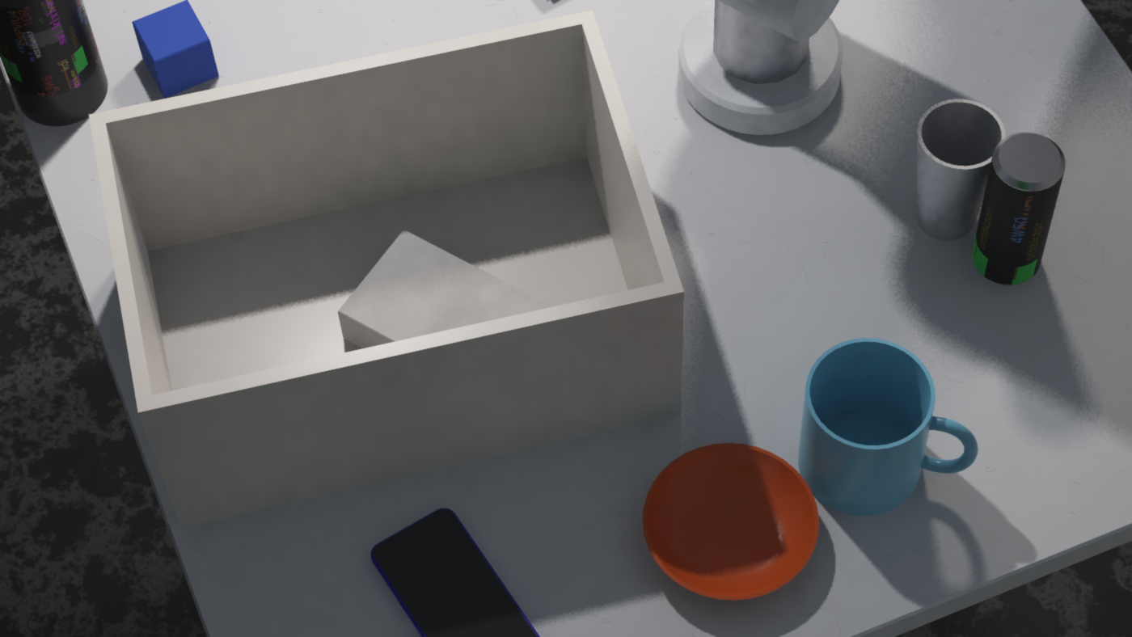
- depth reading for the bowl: 5.5 feet.
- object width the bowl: 0.4 feet.
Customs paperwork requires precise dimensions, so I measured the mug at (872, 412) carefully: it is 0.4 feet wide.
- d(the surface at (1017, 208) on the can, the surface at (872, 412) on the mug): 0.6 feet.
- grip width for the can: 0.2 feet.
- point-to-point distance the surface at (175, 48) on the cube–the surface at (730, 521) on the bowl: 2.1 feet.
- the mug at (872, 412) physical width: 0.4 feet.
